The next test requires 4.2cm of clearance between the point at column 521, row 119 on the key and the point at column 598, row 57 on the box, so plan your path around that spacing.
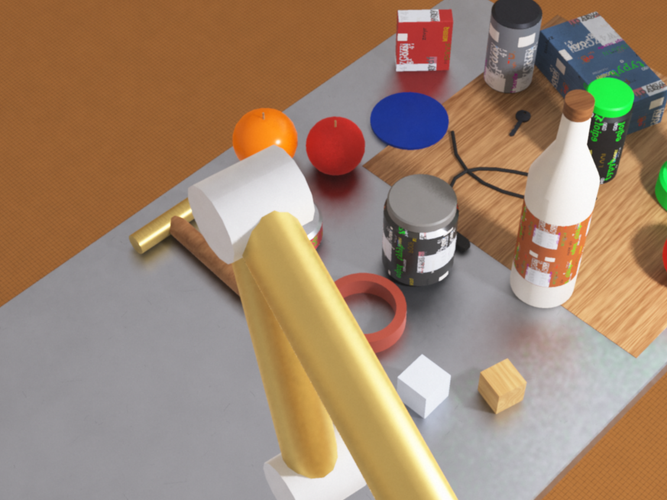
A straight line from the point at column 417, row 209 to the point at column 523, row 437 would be 27.8cm long.
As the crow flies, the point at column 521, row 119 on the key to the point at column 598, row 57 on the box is 12.9cm.
